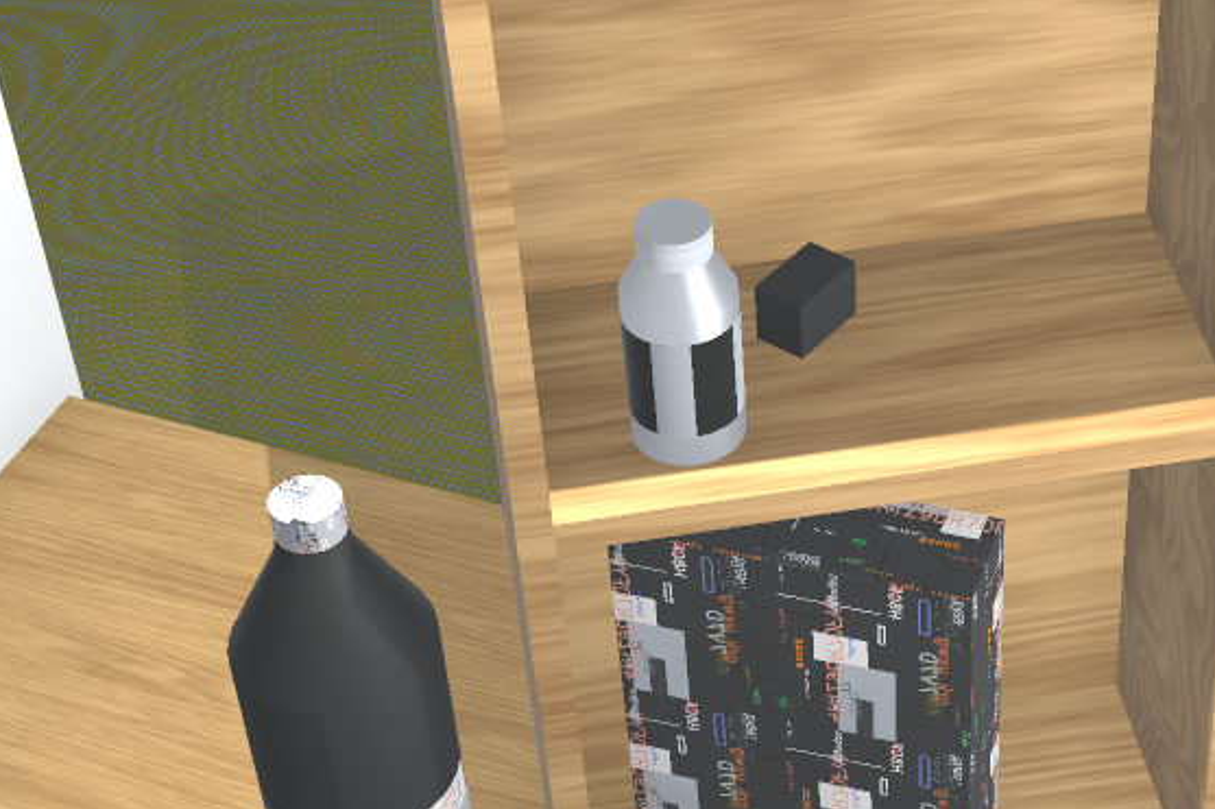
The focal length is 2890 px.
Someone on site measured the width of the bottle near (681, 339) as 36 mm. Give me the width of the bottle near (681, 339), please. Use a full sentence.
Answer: Width-wise, the bottle near (681, 339) comes in at 36 mm.
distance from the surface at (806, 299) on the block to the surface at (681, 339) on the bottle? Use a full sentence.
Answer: The vector from the surface at (806, 299) on the block to the surface at (681, 339) on the bottle has a length of 74 mm.
